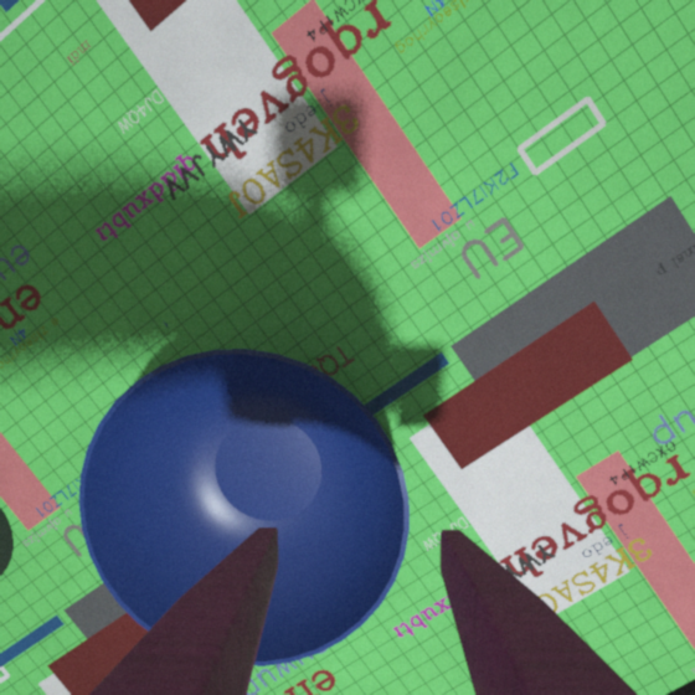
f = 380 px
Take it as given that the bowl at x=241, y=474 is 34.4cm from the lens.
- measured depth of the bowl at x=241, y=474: 34.4cm
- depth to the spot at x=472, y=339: 32.6cm
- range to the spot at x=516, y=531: 34.3cm
